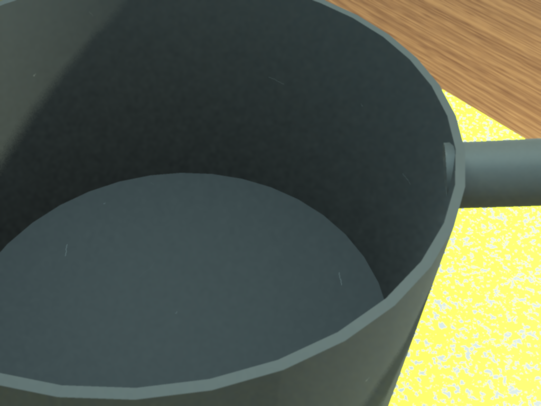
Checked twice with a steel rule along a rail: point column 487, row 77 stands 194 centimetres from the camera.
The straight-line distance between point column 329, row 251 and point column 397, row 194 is 7 centimetres.
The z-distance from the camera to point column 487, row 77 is 194 centimetres.
